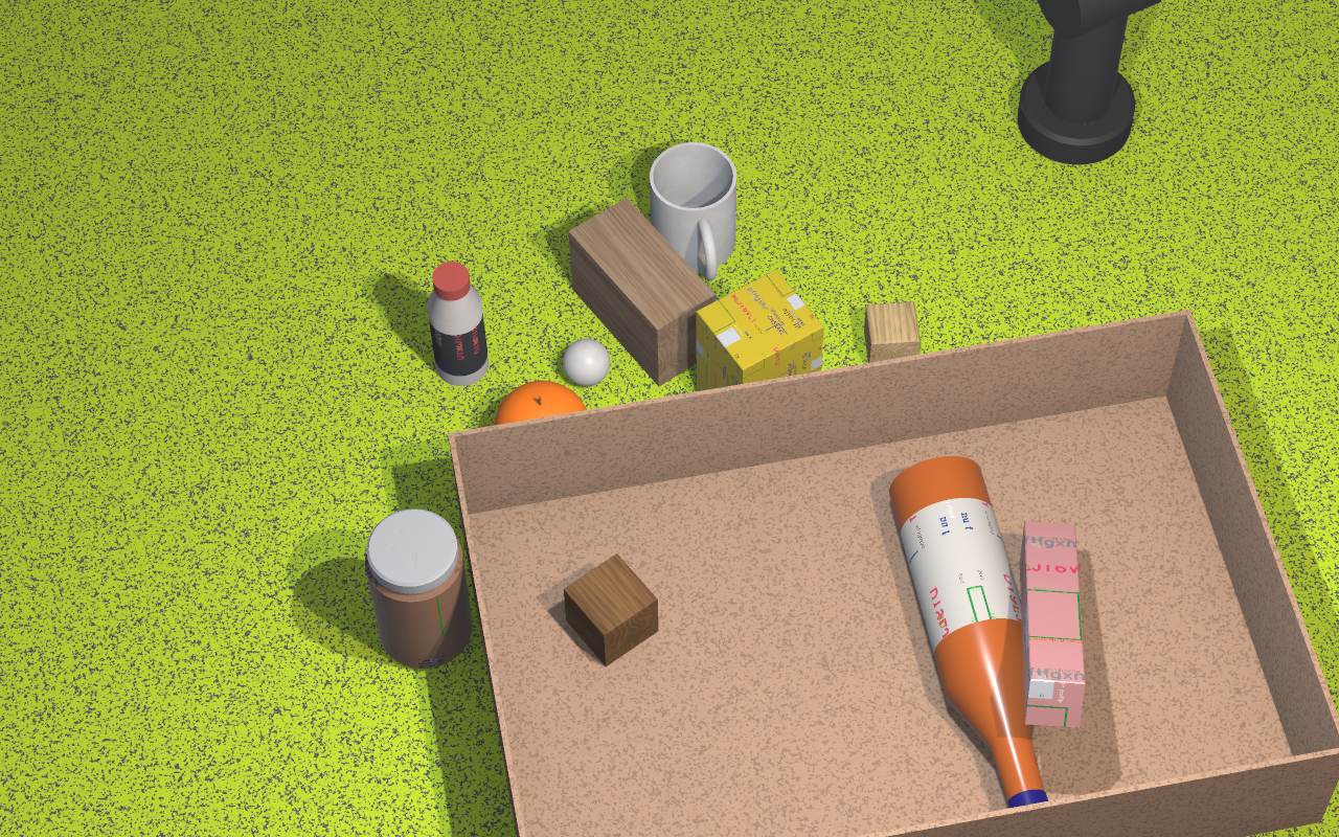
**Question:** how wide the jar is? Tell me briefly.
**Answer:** Something like 0.07 metres.

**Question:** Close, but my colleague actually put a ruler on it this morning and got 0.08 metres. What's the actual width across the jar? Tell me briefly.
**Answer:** 0.08 metres

